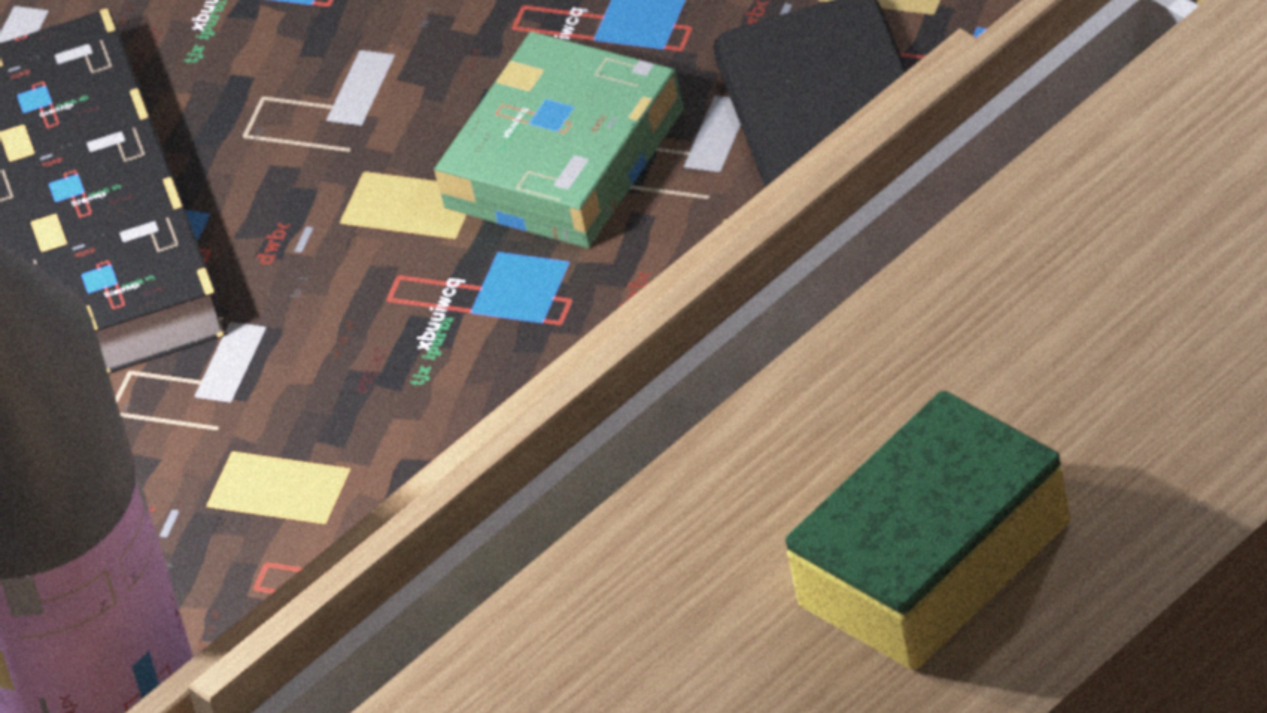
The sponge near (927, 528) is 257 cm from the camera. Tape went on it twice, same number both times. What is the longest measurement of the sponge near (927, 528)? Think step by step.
Distance = 257.0 cm (given)
Endpoints: (831, 622), (1025, 434)
Apparent span = √((1025 − 831)² + (622 − 434)²) = 270 px
Focal length ≈ 7890 px
True span = distance × apparent span / focal length = 257.0 × 270 / 7890 = 8.8 cm
